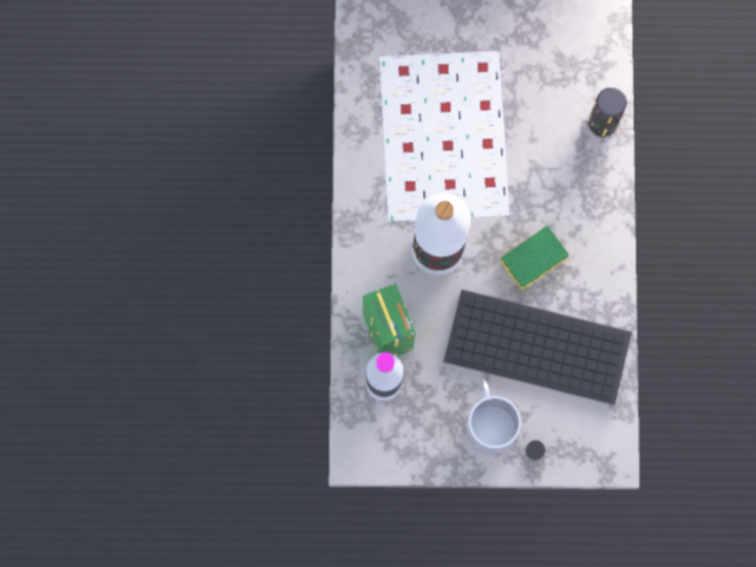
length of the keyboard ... 30 cm
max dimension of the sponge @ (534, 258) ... 10 cm
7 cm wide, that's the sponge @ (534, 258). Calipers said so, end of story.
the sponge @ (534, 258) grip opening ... 7 cm
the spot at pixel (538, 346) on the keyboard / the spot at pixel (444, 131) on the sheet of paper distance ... 45 cm
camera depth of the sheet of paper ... 386 cm
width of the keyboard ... 14 cm
